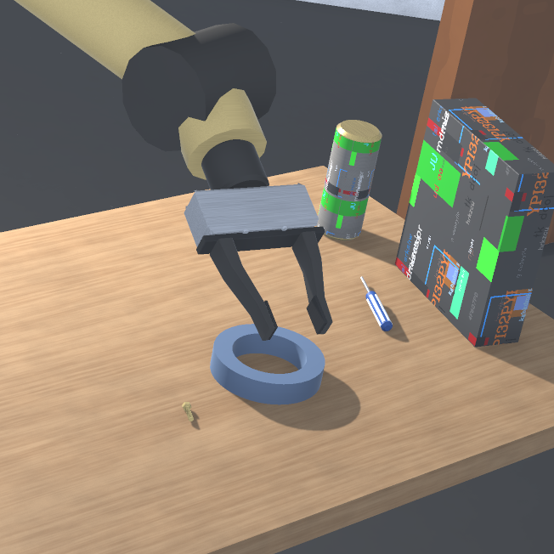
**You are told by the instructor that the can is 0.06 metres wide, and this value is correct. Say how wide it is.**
0.06 metres wide.

